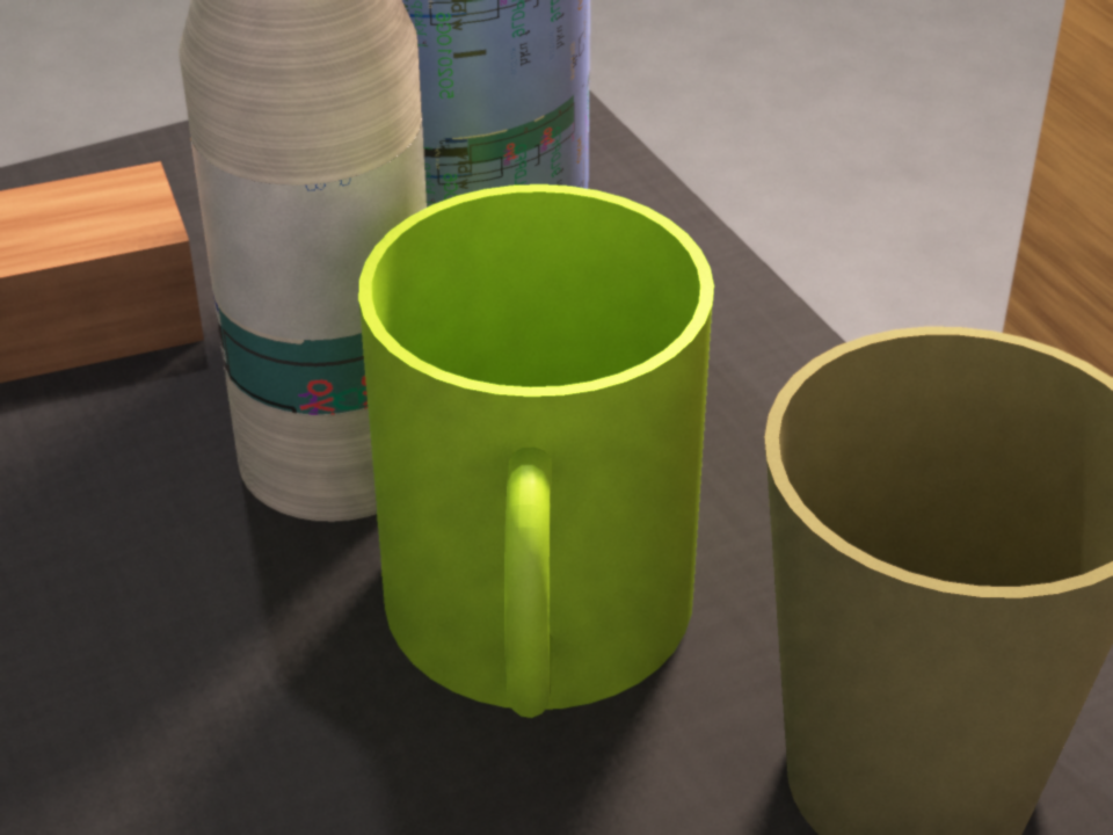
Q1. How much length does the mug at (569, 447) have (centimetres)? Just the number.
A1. 13.6

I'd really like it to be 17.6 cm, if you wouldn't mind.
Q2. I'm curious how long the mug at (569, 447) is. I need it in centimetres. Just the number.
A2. 13.6

